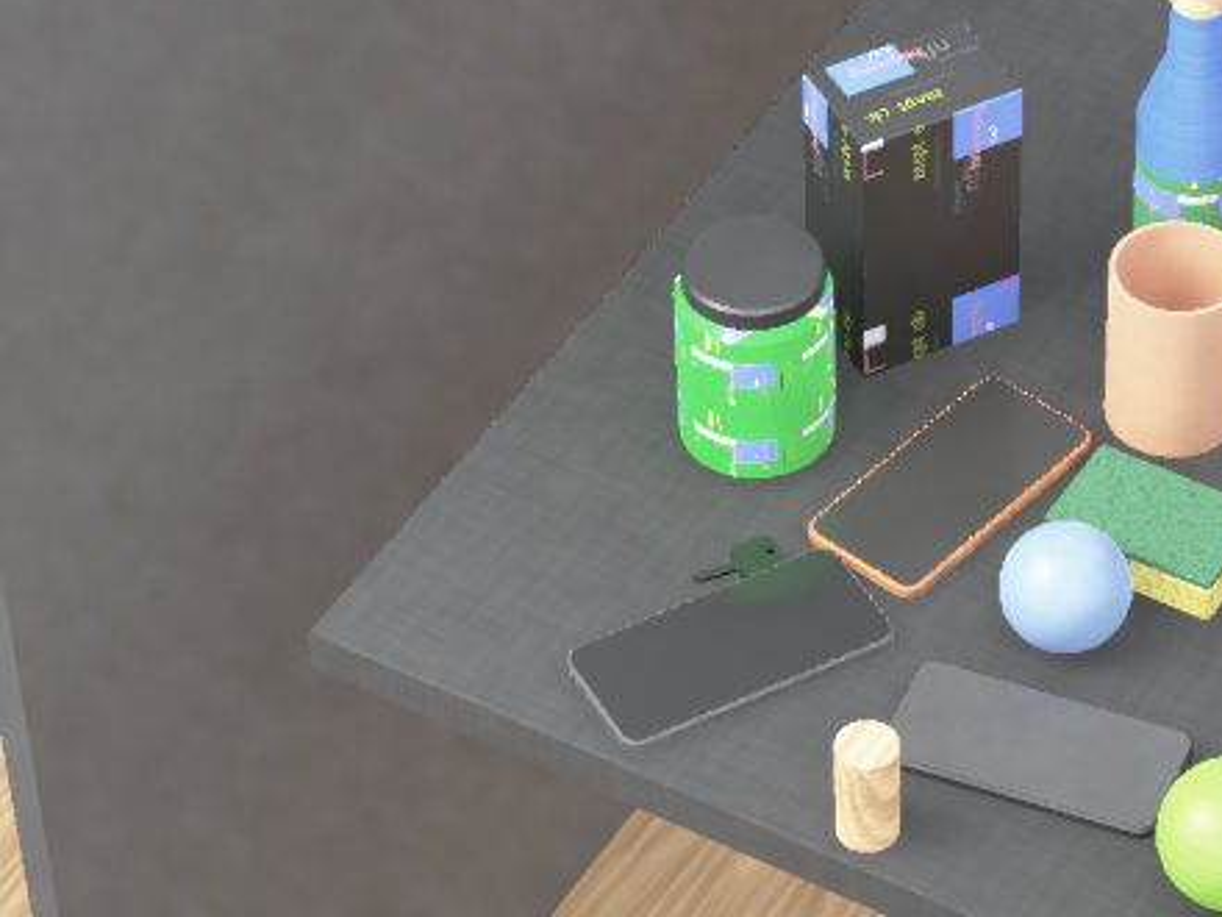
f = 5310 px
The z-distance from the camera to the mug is 272 cm.
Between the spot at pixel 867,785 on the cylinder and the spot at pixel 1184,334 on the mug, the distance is 32 cm.
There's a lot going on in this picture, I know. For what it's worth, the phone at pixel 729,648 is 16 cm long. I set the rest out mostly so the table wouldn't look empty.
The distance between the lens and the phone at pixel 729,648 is 272 cm.
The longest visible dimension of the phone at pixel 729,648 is 16 cm.
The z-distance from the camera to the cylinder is 259 cm.
